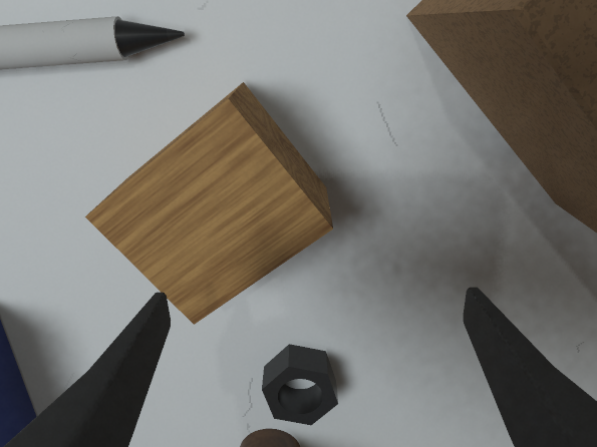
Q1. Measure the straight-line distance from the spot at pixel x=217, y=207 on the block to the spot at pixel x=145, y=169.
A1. 21 millimeters

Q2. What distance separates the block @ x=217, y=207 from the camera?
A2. 128 millimeters

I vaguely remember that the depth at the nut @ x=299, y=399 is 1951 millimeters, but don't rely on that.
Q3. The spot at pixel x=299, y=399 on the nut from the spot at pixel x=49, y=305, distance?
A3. 103 millimeters

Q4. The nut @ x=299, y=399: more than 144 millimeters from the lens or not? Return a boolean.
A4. True

